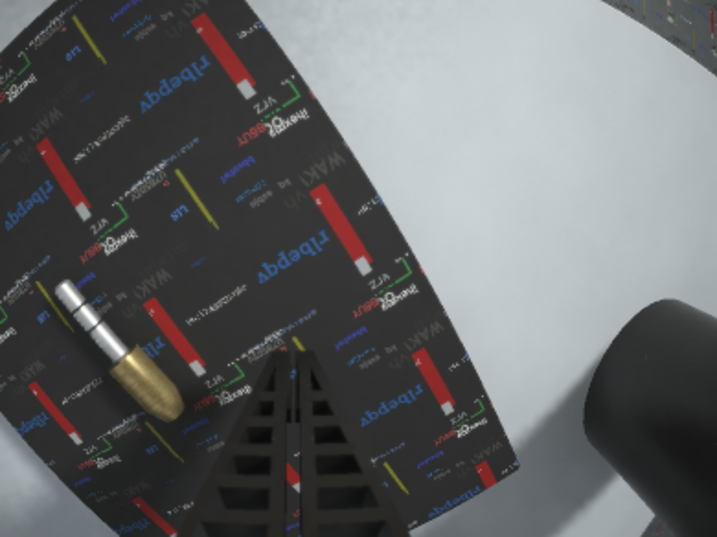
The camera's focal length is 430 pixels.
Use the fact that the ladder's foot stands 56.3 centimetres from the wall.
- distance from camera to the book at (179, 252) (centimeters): 11.8
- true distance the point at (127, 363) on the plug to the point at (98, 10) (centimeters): 10.8
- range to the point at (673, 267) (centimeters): 17.9
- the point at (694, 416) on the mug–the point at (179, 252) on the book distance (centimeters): 18.9
